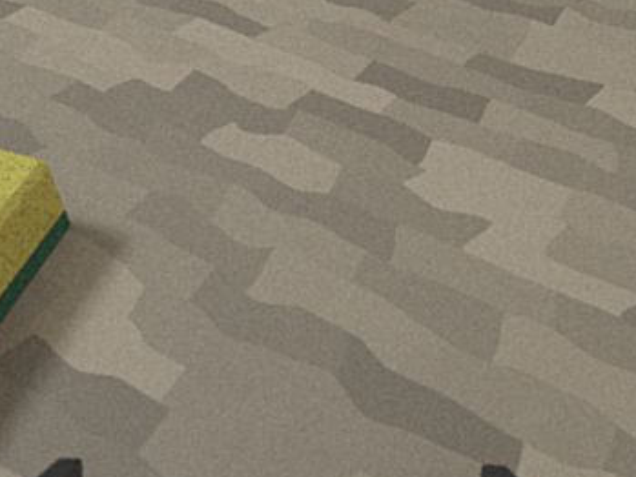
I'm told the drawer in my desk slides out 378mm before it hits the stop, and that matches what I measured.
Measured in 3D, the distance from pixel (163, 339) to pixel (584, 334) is 103mm.
